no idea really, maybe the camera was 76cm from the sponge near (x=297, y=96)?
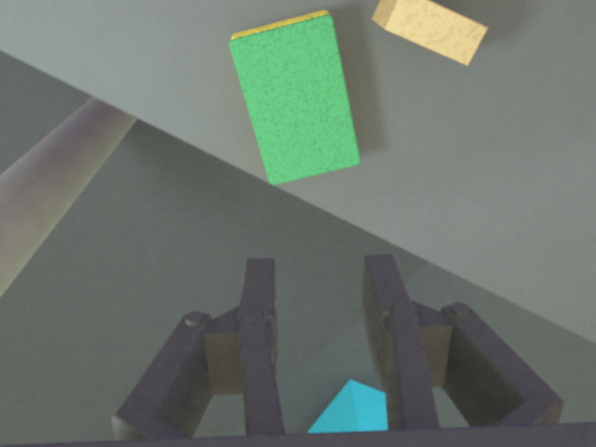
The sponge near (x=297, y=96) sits 37.6cm from the camera.
